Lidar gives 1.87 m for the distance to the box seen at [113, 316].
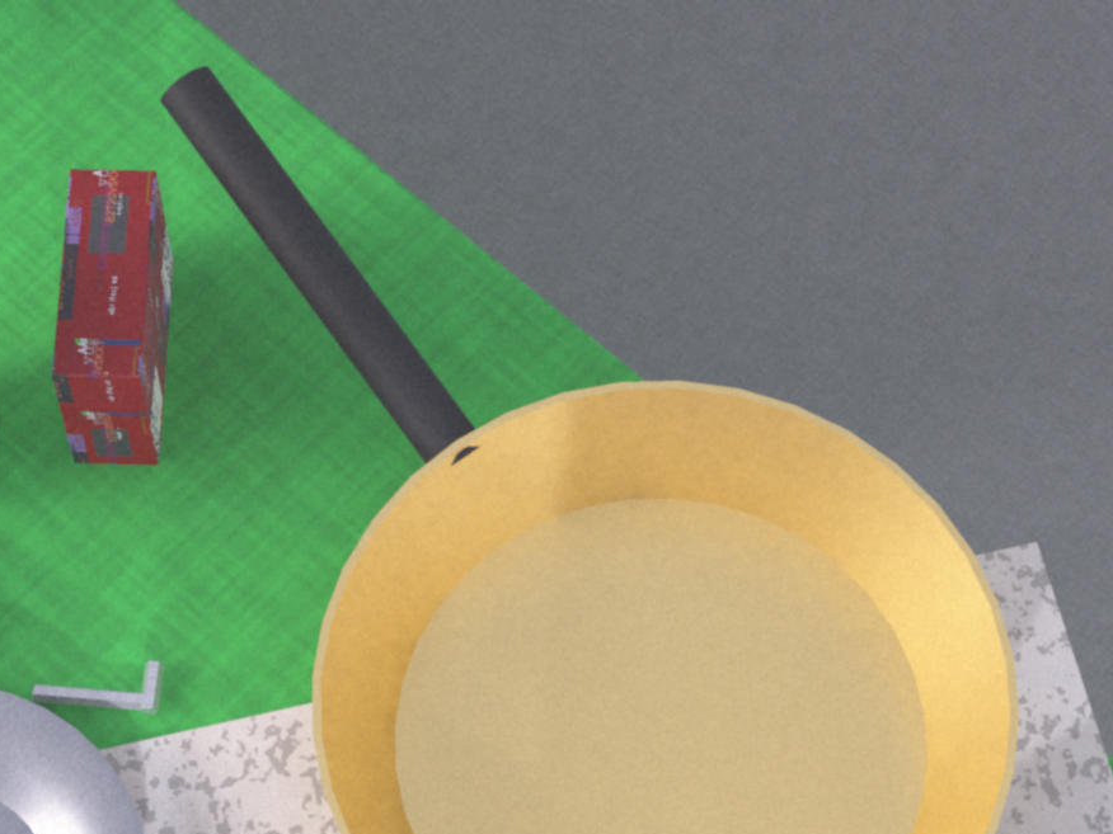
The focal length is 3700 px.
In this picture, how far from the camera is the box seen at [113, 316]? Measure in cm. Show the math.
Depth: about 187.0 cm (given)
There's nothing to calculate: the depth is 187.0 cm.
